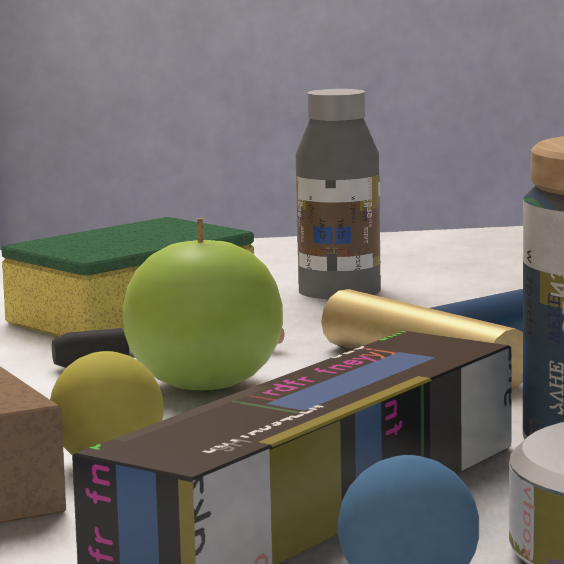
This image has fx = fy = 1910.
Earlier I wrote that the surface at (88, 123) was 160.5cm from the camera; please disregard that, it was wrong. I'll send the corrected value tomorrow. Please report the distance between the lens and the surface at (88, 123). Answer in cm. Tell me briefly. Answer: The surface at (88, 123) sits 218.1 centimetres from the camera.
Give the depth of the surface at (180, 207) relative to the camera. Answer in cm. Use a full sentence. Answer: Measured from the camera, the surface at (180, 207) is 221.4 centimetres away.
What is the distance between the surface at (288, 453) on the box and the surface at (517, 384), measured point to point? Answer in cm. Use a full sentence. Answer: The segment joining the surface at (288, 453) on the box and the surface at (517, 384) has a length of 22.6 centimetres.
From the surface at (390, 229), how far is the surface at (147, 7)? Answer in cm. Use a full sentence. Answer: Measured point to point, the surface at (390, 229) and the surface at (147, 7) are 38.5 centimetres apart.
